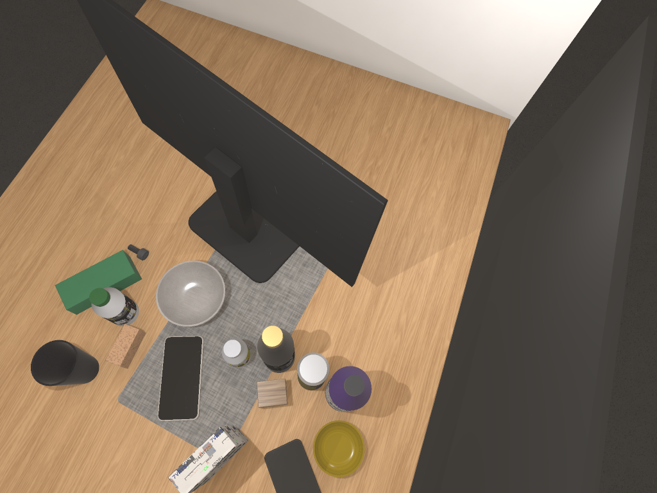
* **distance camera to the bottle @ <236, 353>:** 76.8 cm
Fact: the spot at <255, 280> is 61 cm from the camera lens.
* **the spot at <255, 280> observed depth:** 61 cm
